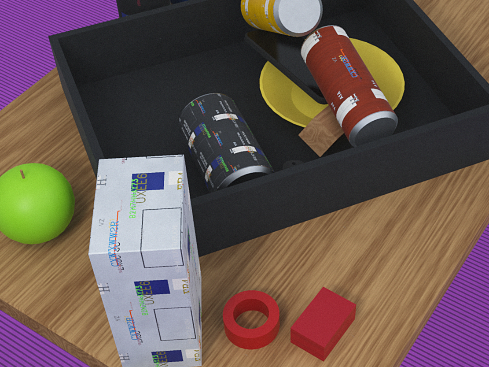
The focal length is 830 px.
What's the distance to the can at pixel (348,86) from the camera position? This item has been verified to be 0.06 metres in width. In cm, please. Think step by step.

True span = 6.0 cm (your figure)
Edges: (325, 98), (370, 73)
Span in pixels = sqrt((370 - 325)^2 + (98 - 73)^2) = 51 px
Distance from the camera = focal length * true span / span in pixels = 830 * 6.0 / 51 = 97.6 cm
